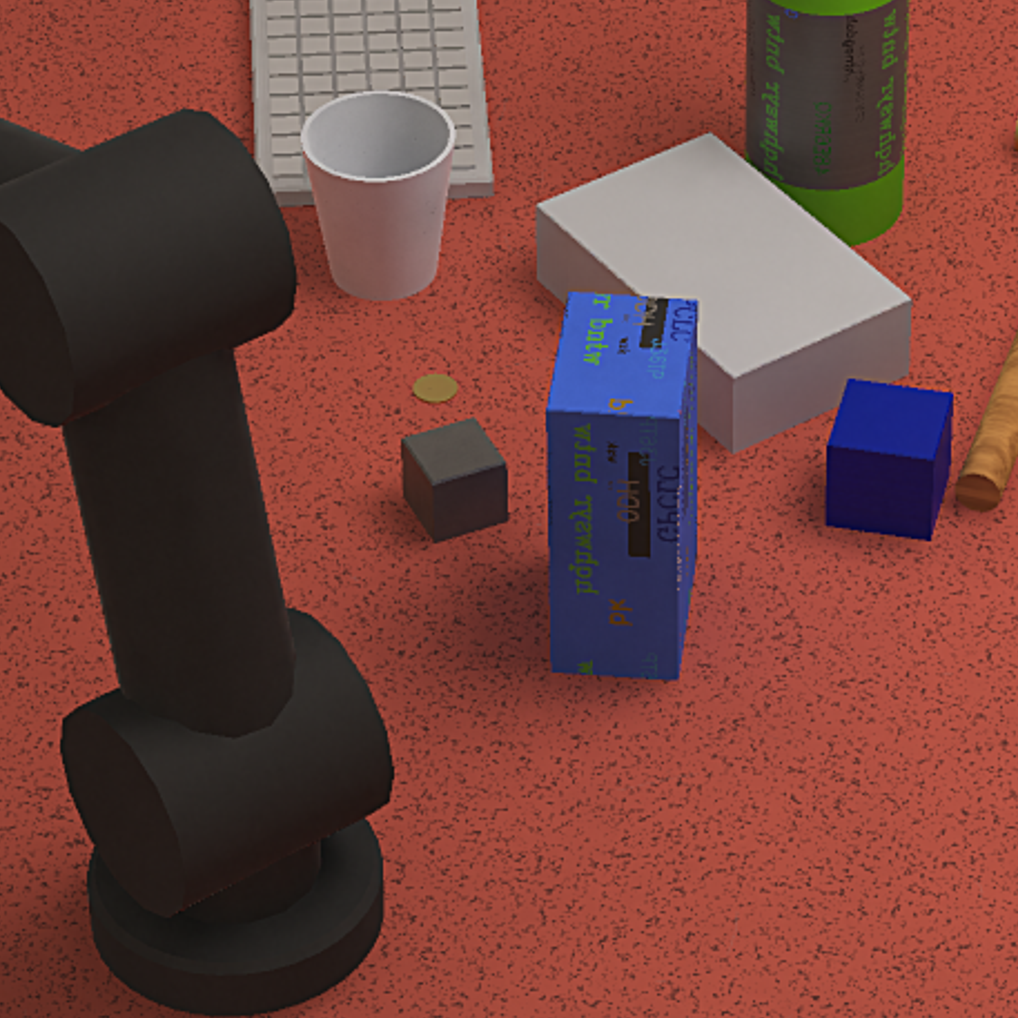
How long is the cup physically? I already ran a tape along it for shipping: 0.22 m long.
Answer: 0.22 m.
